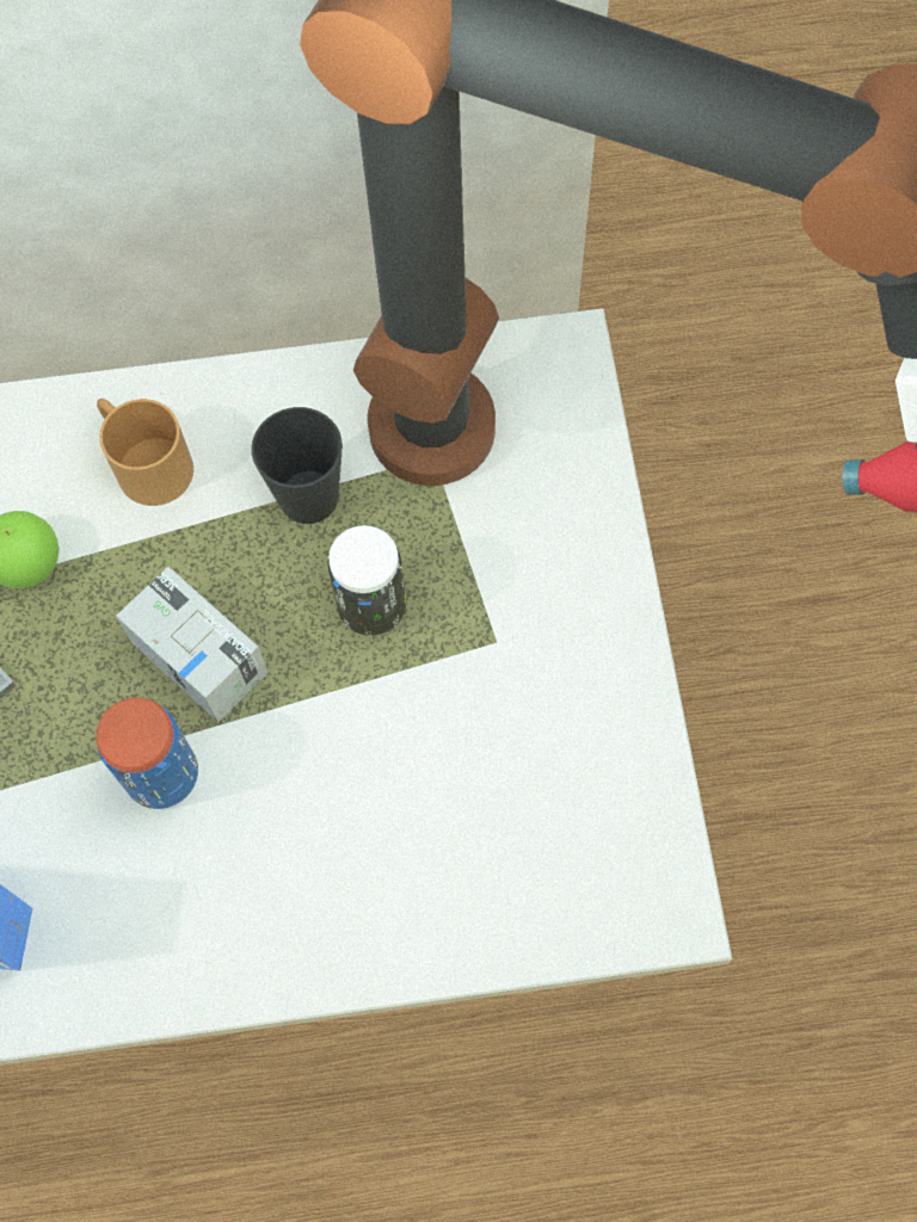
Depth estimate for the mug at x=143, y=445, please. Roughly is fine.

approximately 1.7 m

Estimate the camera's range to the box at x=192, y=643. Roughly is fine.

approximately 1.5 m

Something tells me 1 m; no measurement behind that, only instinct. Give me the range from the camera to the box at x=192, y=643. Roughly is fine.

approximately 1.5 m

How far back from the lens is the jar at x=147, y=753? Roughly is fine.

approximately 1.4 m

